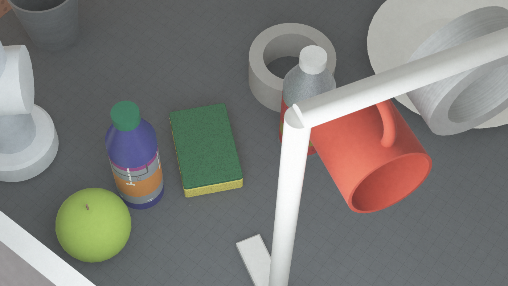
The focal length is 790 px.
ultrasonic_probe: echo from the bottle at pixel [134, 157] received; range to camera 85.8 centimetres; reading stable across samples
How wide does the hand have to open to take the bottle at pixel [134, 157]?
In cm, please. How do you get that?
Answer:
Distance from the camera = 85.8 cm (from the question)
Edge pixels: (109, 159), (158, 150)
Apparent size = sqrt((158 - 109)^2 + (159 - 150)^2) = 50 px
Actual size = distance from the camera * apparent size / focal length = 85.8 * 50 / 790 = 5.4 cm
